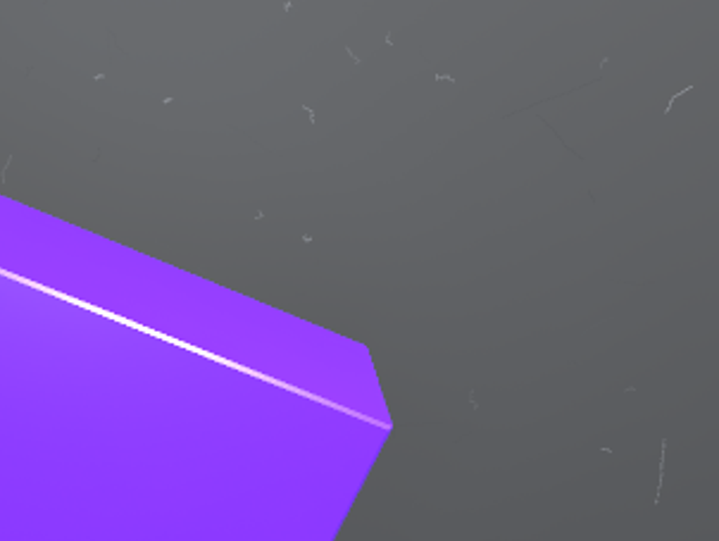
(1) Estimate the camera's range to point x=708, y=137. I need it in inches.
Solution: It's about 11.4 inches away.
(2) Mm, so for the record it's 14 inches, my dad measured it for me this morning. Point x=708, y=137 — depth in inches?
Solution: 14 inches, as you mentioned.
